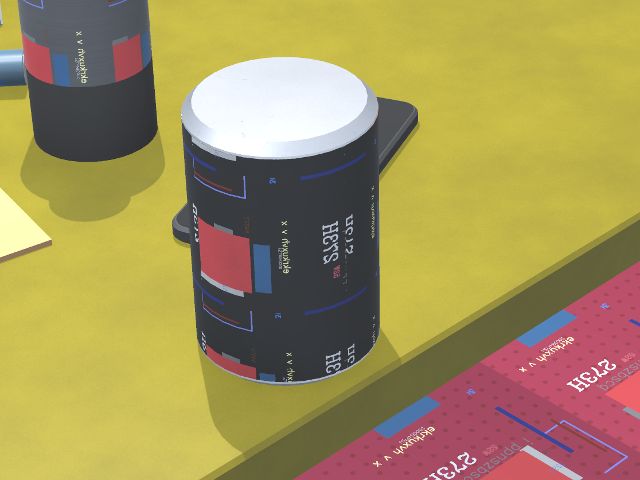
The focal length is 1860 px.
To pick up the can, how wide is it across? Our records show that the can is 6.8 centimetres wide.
6.8 centimetres.
